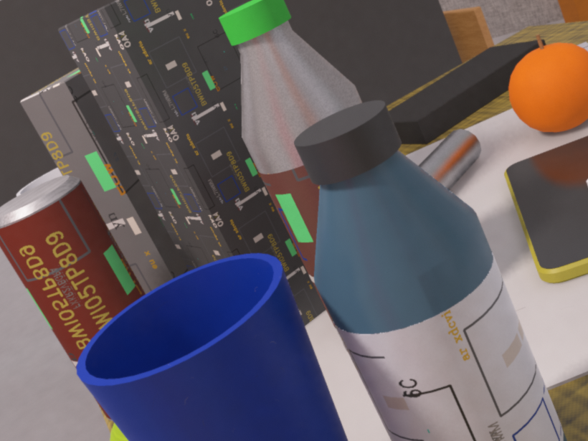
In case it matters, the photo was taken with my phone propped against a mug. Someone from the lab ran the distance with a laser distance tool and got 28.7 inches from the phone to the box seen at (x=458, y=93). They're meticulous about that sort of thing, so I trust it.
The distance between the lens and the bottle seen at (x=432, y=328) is 10.1 inches.
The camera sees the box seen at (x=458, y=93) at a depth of 28.7 inches.
